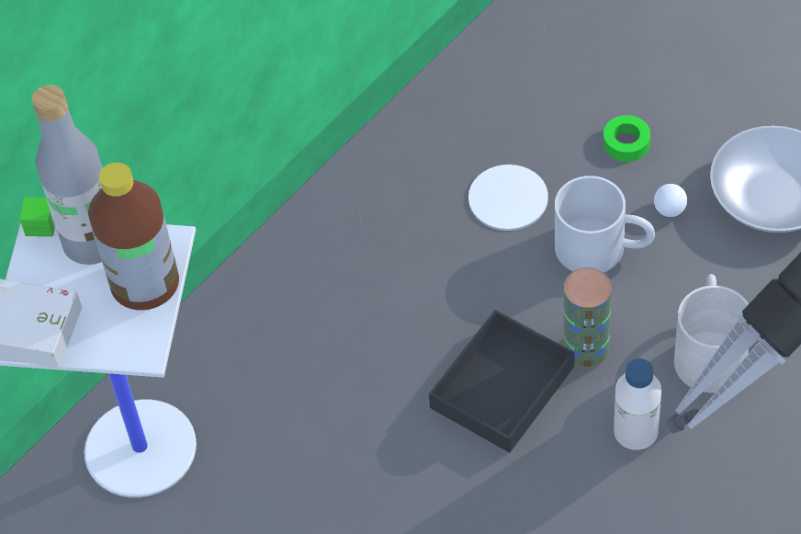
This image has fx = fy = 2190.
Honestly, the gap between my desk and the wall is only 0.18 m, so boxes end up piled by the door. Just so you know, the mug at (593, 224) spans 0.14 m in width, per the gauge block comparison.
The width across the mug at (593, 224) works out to 0.14 m.
